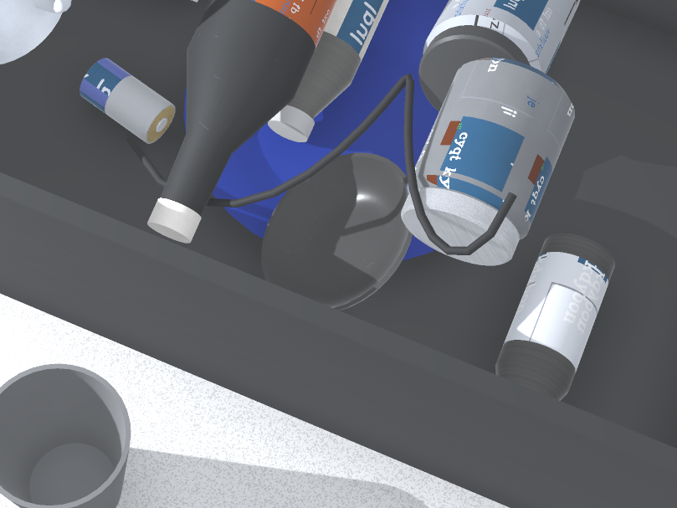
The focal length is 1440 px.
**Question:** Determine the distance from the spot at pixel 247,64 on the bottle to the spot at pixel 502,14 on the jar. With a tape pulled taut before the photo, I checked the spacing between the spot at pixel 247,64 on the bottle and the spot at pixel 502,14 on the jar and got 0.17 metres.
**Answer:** Taking depth into account, the spot at pixel 247,64 on the bottle and the spot at pixel 502,14 on the jar are 0.17 metres apart.

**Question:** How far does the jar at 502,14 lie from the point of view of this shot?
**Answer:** The depth of the jar at 502,14 is 0.935 metres.

